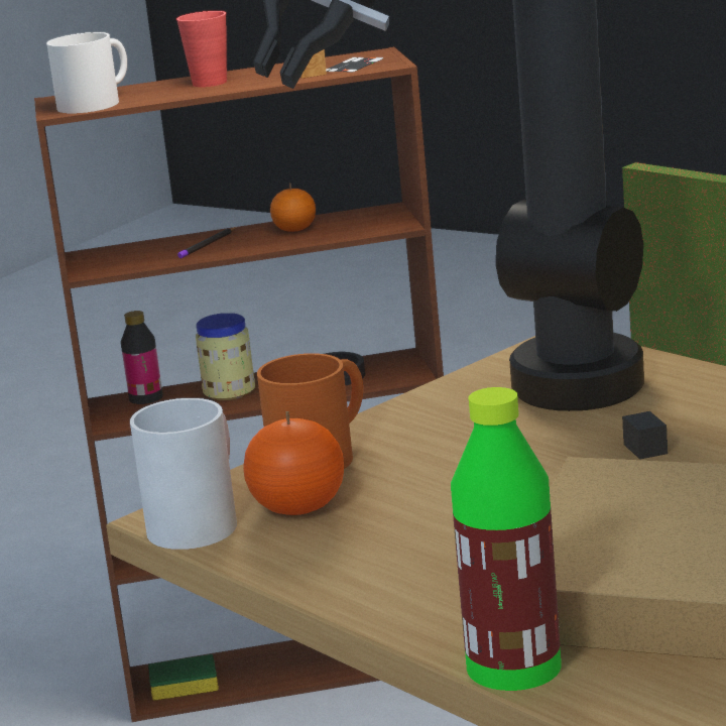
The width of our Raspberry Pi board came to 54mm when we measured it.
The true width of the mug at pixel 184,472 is 70mm.
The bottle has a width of 60mm.
